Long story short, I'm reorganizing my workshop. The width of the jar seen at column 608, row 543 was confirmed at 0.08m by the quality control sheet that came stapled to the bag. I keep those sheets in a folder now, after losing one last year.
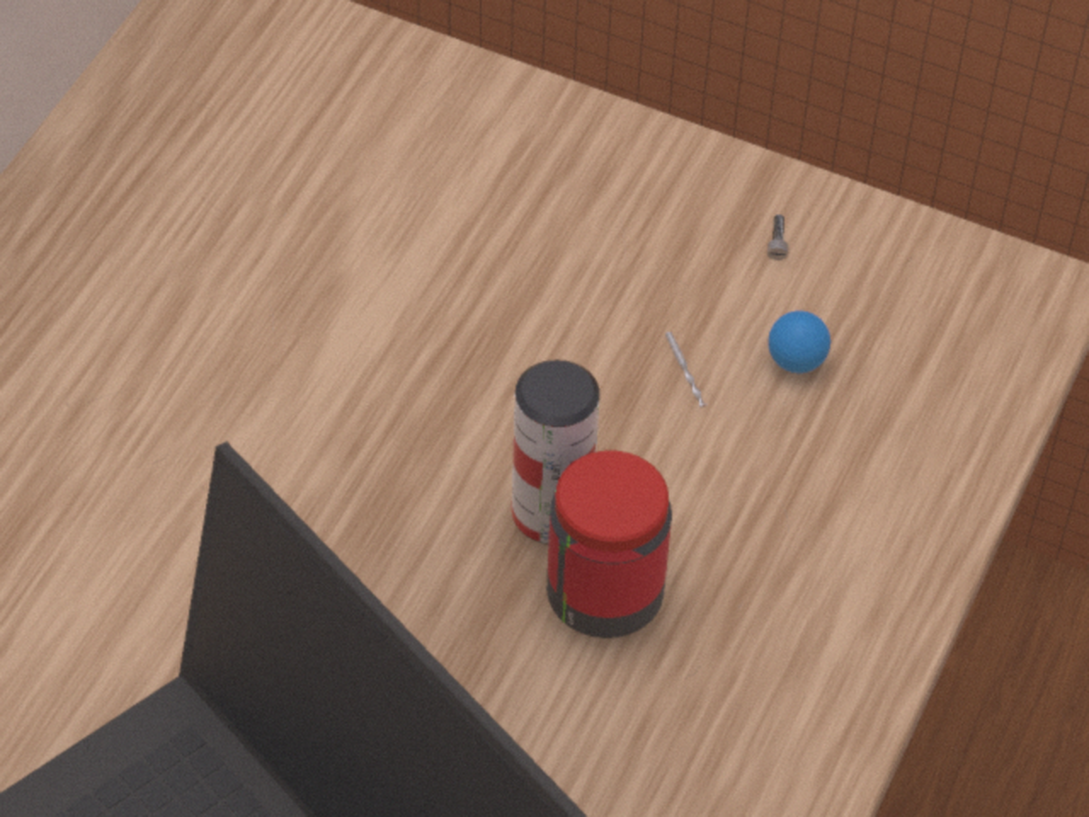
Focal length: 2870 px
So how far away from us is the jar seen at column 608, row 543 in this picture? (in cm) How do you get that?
Physical span ≈ 8.0 cm (given)
Edges: (548, 541), (667, 546)
Apparent span = √((667 - 548)² + (546 - 541)²) = 119 px
Distance = focal length · physical span / apparent span = 2870 · 8.0 / 119 = 192.9 cm
